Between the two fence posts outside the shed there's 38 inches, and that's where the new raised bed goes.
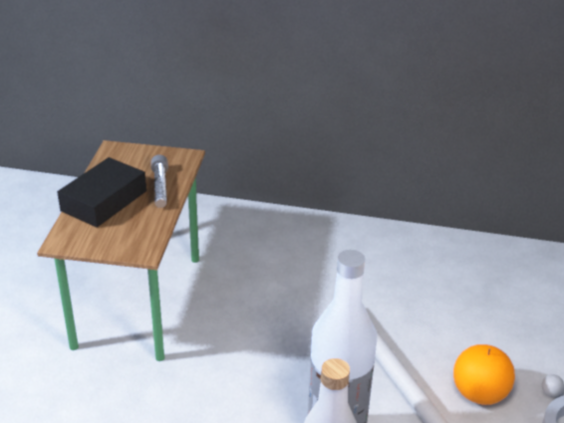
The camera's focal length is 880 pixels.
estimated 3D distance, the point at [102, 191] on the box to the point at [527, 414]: 25.3 inches.
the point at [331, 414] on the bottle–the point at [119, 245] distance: 14.6 inches.
